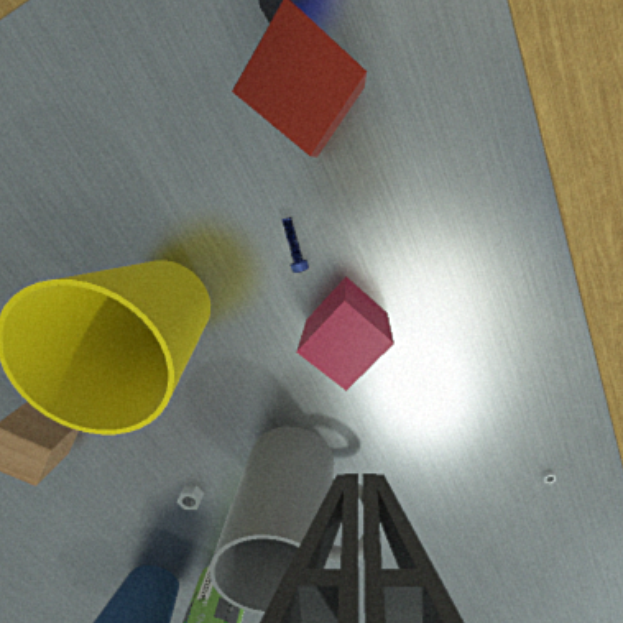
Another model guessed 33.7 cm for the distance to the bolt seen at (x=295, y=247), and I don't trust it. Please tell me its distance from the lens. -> ~28.4 cm
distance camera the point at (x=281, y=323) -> ~31.4 cm
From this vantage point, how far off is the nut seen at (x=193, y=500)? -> ~38.1 cm
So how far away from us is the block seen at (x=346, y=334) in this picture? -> ~25 cm
